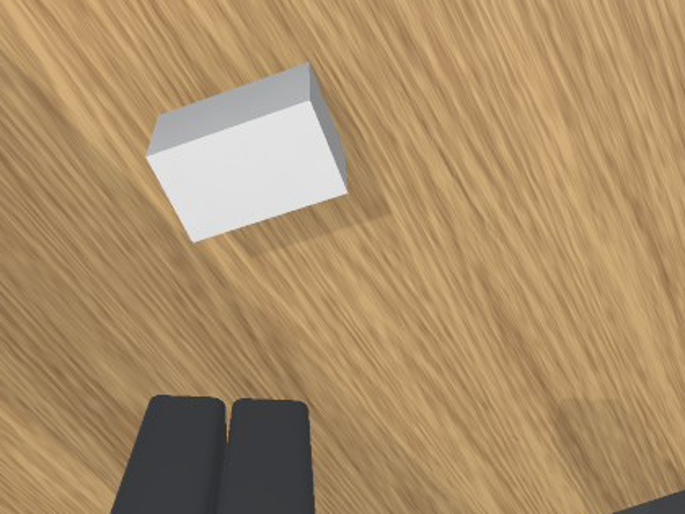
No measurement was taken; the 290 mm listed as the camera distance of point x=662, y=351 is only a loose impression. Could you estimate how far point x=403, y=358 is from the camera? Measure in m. 0.344 m
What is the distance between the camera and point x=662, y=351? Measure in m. 0.347 m
